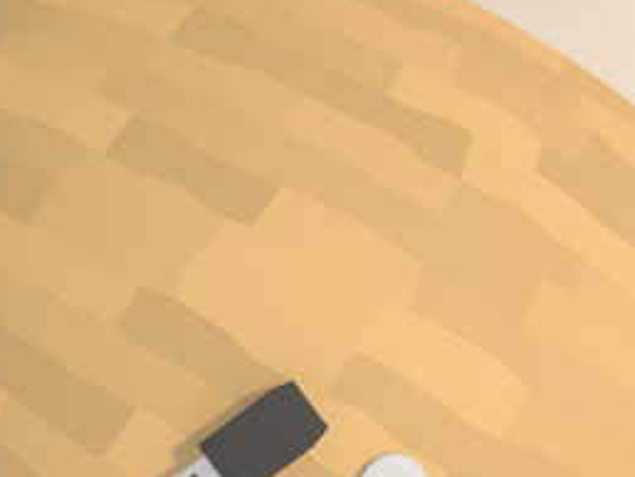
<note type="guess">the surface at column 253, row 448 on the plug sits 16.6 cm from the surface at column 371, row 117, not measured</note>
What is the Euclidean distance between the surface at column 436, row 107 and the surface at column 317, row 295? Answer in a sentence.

It's about 7.4 cm.

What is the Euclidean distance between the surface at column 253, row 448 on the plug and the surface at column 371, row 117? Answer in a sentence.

It's about 10.5 cm.

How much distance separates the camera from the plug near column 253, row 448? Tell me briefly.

Looks like 12.4 cm.

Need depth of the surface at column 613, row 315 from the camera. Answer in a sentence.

The surface at column 613, row 315 sits about 15 cm away.

